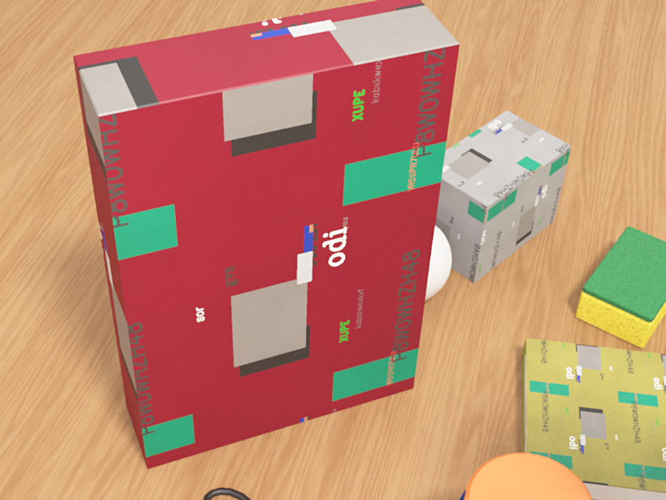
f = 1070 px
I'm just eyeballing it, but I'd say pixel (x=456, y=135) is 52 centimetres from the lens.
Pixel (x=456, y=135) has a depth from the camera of 98 centimetres.
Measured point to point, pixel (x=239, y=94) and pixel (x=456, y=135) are 48 centimetres apart.
